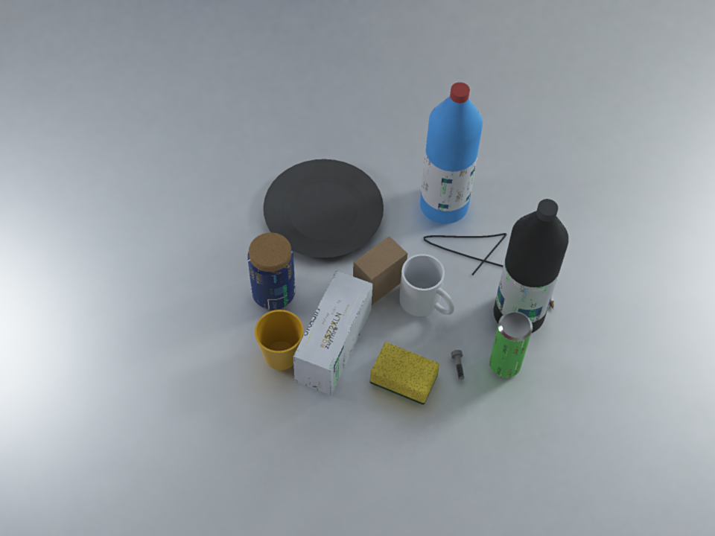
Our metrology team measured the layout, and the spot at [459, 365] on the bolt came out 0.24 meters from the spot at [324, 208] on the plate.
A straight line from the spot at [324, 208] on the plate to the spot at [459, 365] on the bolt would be 0.24 meters long.
